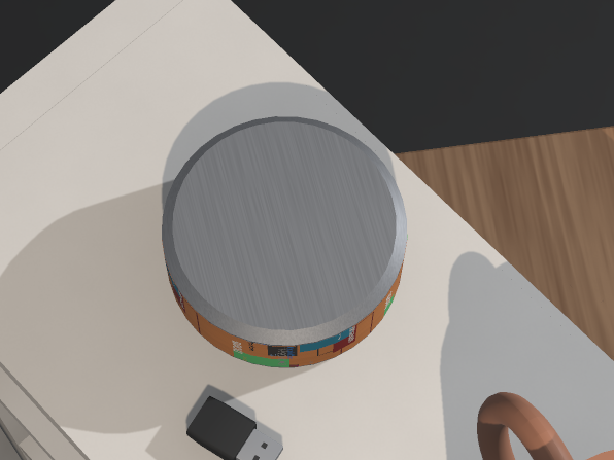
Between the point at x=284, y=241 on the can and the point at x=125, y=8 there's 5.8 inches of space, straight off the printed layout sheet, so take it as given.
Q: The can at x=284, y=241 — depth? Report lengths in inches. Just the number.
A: 25.6
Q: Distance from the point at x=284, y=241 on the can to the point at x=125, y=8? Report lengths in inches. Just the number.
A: 5.8
